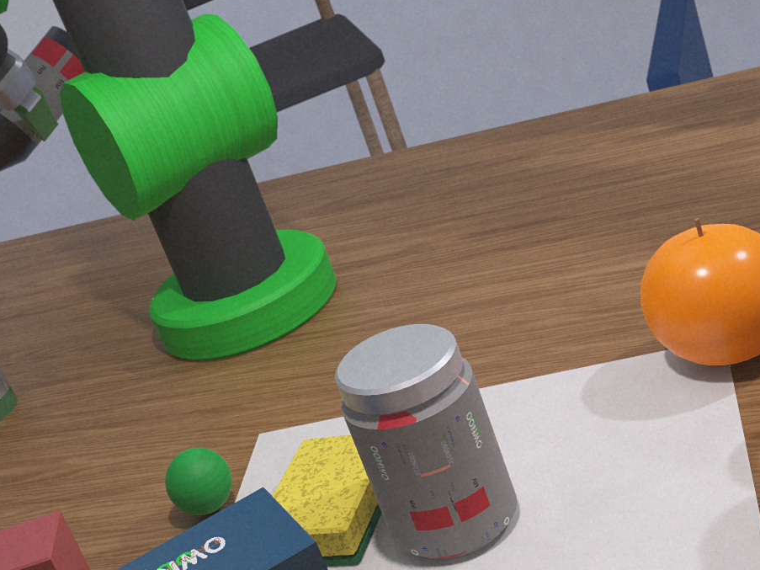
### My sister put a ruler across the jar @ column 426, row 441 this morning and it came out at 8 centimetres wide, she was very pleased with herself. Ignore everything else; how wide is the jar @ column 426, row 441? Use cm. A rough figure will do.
8 centimetres

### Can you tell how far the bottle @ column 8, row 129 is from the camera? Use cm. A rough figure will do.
The camera is 161 centimetres from the bottle @ column 8, row 129.

